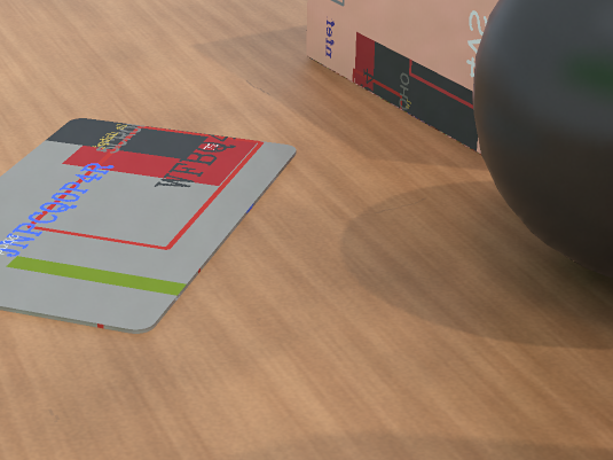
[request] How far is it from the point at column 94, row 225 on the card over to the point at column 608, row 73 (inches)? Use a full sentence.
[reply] A string stretched from the point at column 94, row 225 on the card to the point at column 608, row 73 would measure 4.1 inches.
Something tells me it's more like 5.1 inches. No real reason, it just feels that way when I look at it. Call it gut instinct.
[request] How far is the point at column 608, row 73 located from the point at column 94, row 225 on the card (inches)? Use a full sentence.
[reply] As the crow flies, the point at column 94, row 225 on the card to the point at column 608, row 73 is 4.1 inches.
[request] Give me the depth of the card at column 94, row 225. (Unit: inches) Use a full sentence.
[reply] The distance between the lens and the card at column 94, row 225 is 11 inches.
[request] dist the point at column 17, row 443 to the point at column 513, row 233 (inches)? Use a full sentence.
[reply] Going straight from the point at column 17, row 443 to the point at column 513, row 233 covers 4.4 inches.
